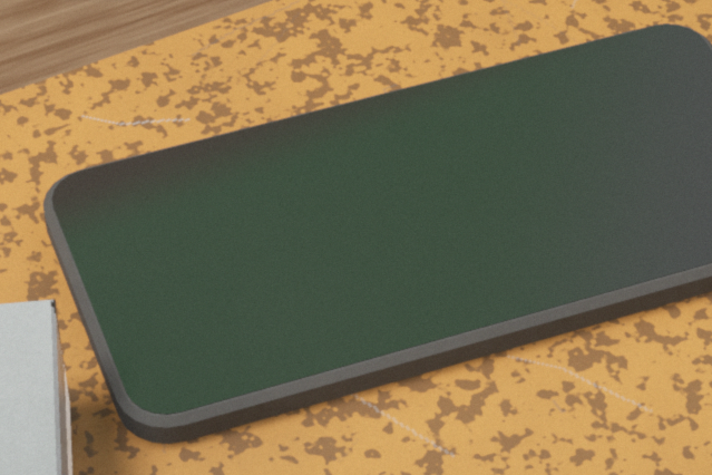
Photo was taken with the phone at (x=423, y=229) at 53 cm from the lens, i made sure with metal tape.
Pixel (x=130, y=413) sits 50 cm from the camera.
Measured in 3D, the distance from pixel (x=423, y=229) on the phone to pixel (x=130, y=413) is 8 cm.
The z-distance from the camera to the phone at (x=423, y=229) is 53 cm.
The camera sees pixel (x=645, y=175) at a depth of 54 cm.
